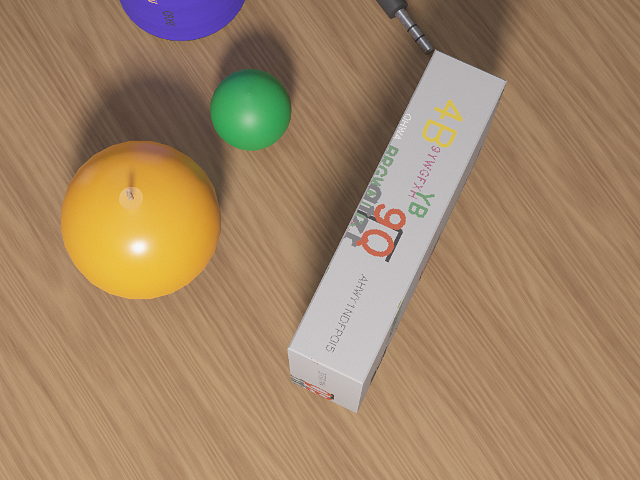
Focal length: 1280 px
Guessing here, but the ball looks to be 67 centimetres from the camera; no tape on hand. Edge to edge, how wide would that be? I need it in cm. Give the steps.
Distance from the camera: about 66.1 cm
Endpoints: (222, 138), (279, 81)
Size in pixels = sqrt((279 - 222)^2 + (138 - 81)^2) = 81 px
Physical size = distance from the camera * size in pixels / focal length = 66.1 * 81 / 1280 = 4.2 cm
